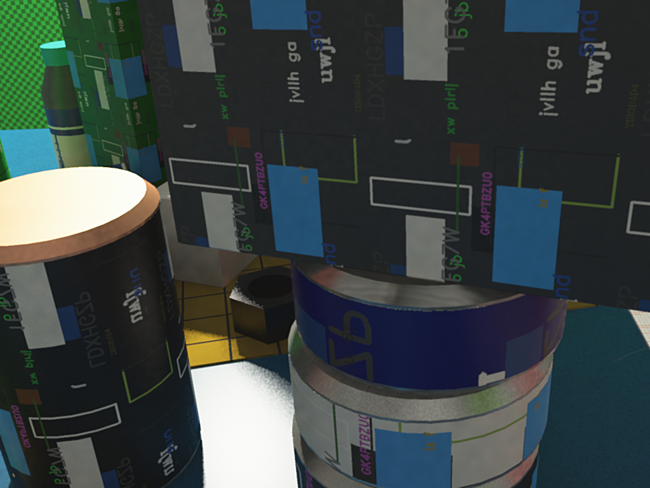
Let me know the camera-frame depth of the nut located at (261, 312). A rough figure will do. The nut located at (261, 312) is at a depth of 34 cm.
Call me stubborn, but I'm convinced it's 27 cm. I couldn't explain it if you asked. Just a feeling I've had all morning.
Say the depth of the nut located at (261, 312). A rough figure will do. The nut located at (261, 312) has a depth from the camera of 34 cm.
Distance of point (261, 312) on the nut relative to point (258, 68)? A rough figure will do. The Euclidean distance from point (261, 312) on the nut to point (258, 68) measures 18 cm.
